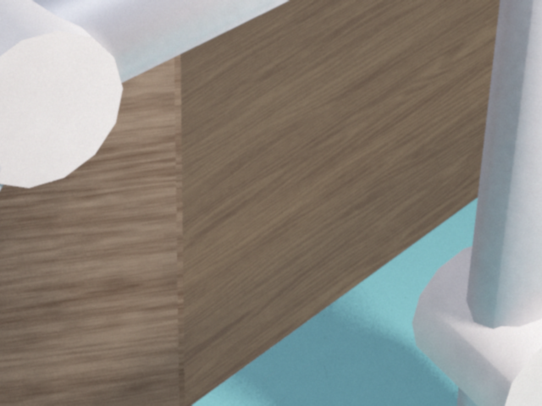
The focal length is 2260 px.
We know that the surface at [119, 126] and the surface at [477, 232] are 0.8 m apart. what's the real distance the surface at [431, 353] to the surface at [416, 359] It comes to 0.2 m.
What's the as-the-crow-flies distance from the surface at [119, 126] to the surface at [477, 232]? 0.8 m
